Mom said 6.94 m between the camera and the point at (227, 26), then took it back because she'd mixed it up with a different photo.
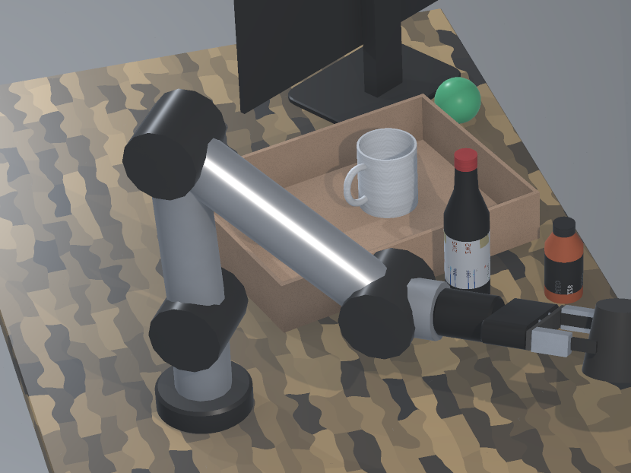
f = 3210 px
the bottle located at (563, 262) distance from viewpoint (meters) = 4.2
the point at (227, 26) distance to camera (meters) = 6.21
